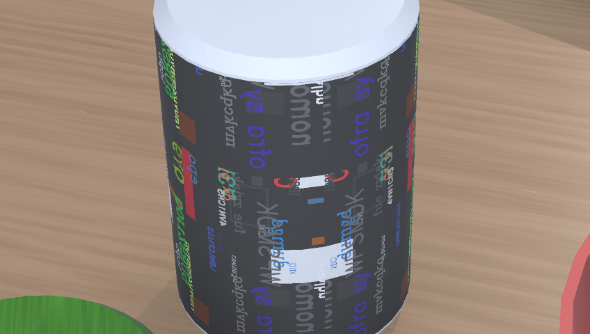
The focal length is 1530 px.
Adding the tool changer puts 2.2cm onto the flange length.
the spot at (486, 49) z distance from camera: 59.5cm
